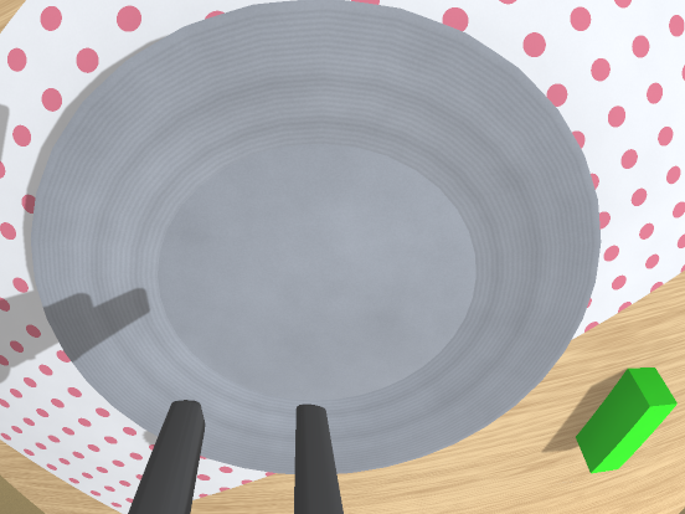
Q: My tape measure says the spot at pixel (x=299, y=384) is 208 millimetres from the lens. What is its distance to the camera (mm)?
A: 208 millimetres
